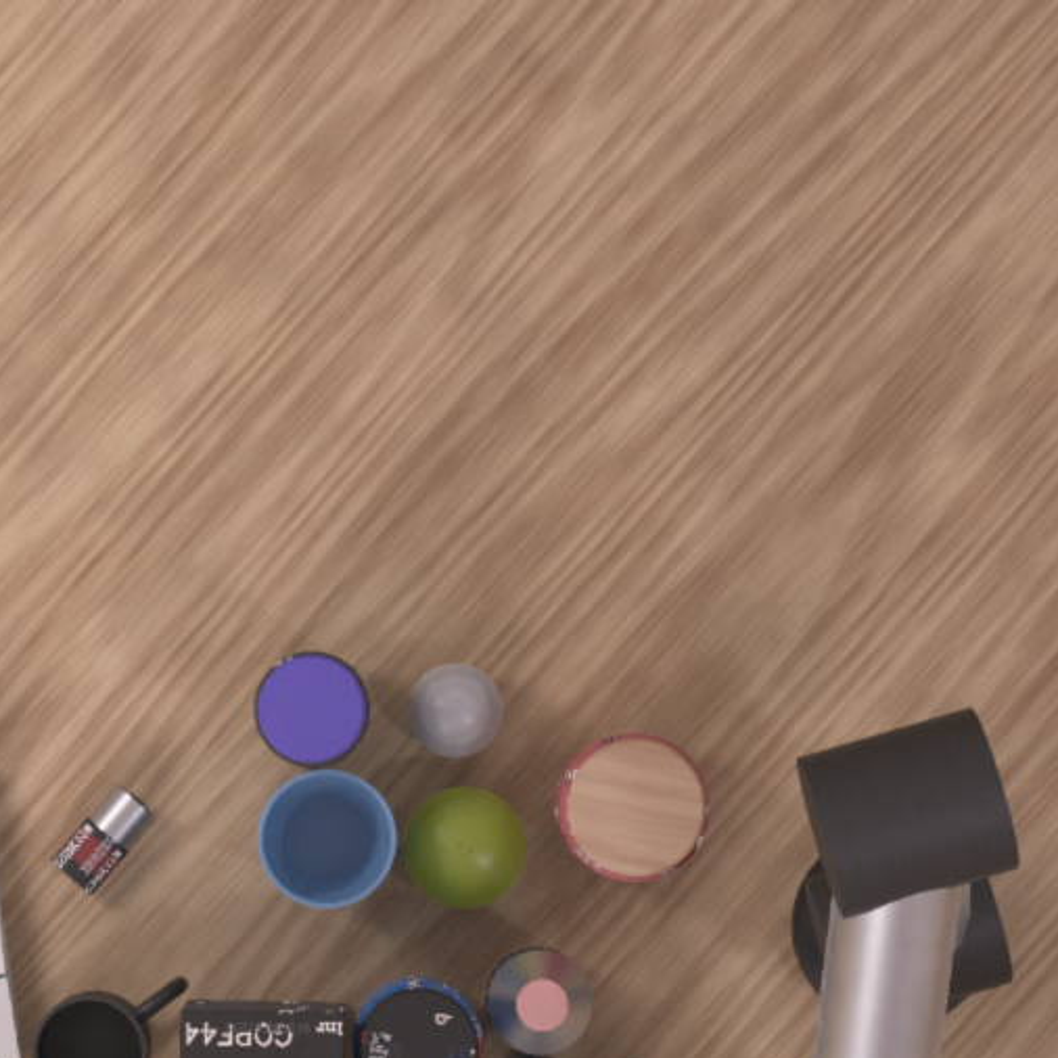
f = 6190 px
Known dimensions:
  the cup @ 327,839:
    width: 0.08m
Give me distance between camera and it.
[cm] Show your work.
Actual size = 8.0 cm (from the question)
Edge pixels: (258, 839), (394, 839)
Size in pixels = 394 - 258 = 136 px
Depth = focal length * actual size / size in pixels = 6190 * 8.0 / 136 = 364.1 cm
